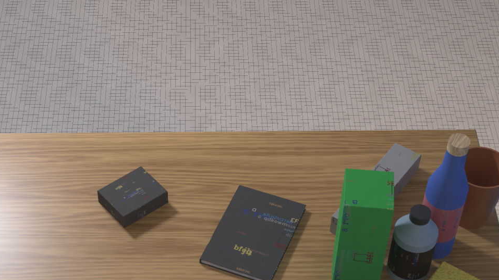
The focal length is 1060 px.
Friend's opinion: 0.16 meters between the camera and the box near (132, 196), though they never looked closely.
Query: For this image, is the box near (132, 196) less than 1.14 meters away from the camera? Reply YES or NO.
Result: NO
